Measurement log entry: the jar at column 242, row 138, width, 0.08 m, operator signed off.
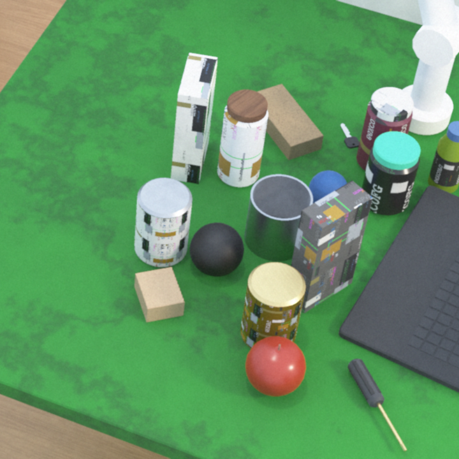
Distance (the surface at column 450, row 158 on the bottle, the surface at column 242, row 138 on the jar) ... 0.41 m
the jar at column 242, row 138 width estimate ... 0.08 m
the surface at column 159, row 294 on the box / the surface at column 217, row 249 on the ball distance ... 0.13 m
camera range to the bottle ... 2.7 m
